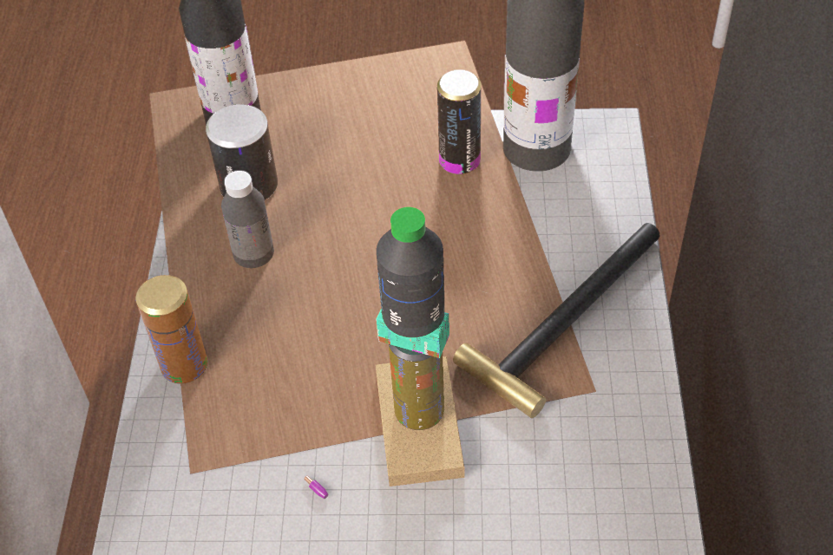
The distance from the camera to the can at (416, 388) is 1177 mm.
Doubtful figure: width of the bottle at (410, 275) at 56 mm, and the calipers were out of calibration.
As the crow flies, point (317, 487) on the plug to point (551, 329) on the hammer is 314 mm.
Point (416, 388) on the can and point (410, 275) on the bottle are 180 mm apart.
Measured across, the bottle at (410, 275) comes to 58 mm.
